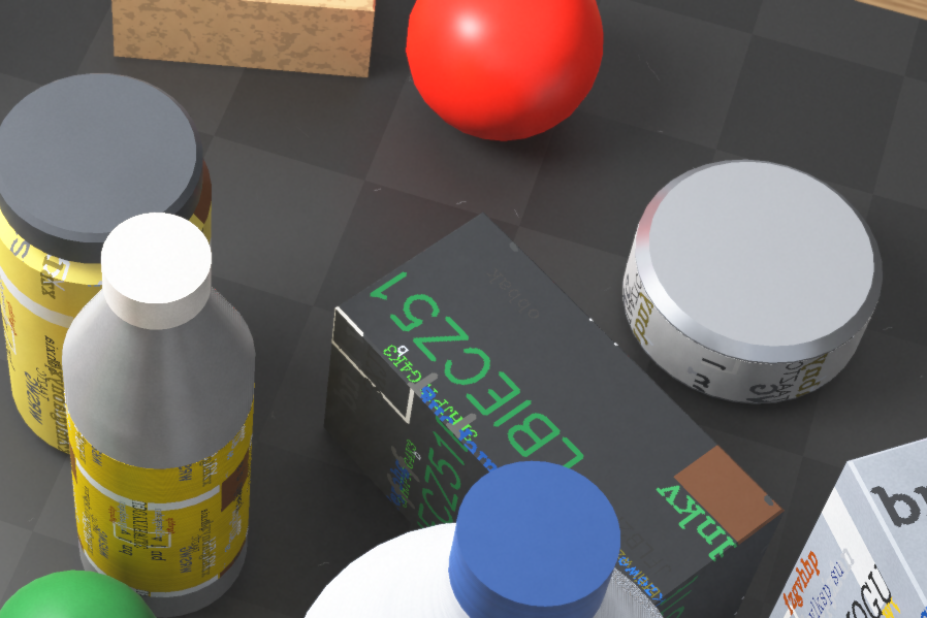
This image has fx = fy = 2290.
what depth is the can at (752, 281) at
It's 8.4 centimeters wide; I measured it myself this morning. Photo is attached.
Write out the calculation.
Physical size ≈ 8.4 cm, as given
Edge pixels: (636, 232), (864, 330)
Apparent size = √((864 − 636)² + (330 − 232)²) = 248 px
Depth = focal length × physical size / apparent size = 2290 × 8.4 / 248 = 77.6 cm
